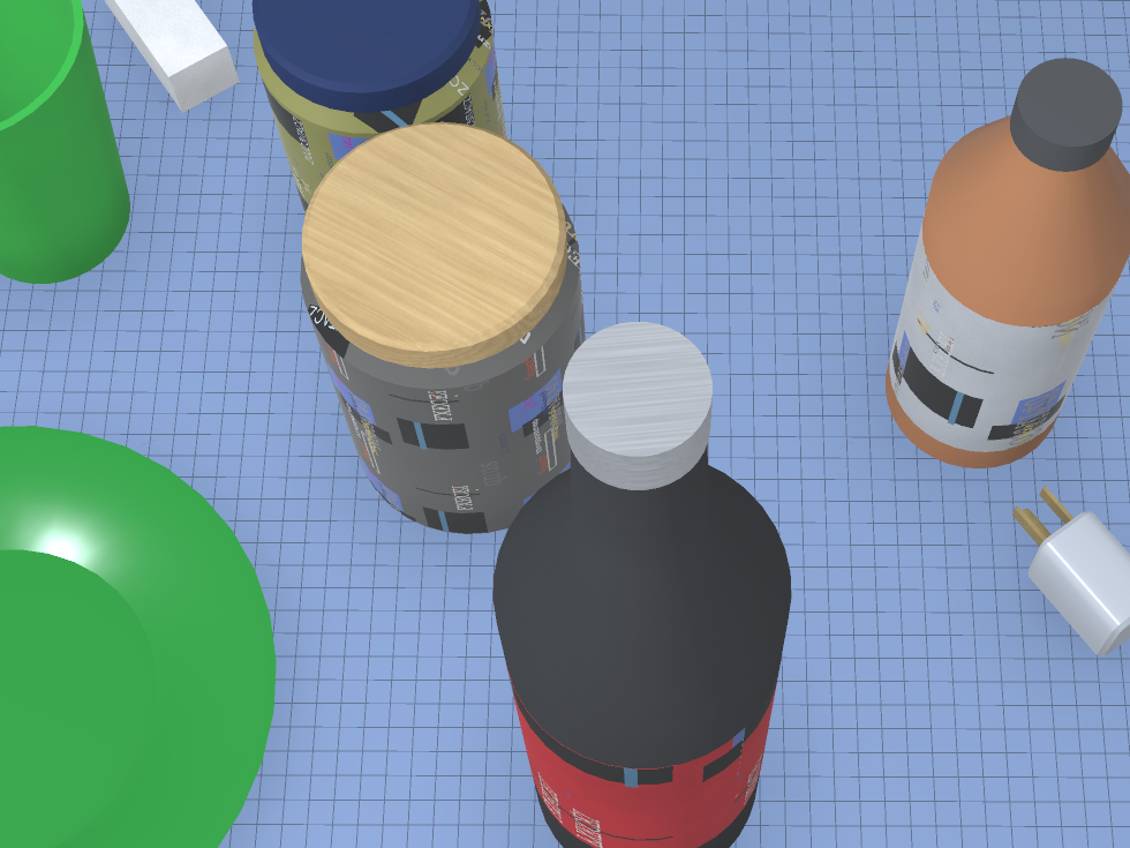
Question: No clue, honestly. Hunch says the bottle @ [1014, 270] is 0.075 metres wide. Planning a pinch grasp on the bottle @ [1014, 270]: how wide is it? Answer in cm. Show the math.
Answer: Distance ≈ 60.6 cm
Opposite edges: (922, 221), (1107, 302)
Apparent size = √((1107 - 922)² + (302 - 221)²) = 202 px
Focal length ≈ 1940 px
Physical size = distance · apparent size / focal length = 60.6 · 202 / 1940 = 6.3 cm
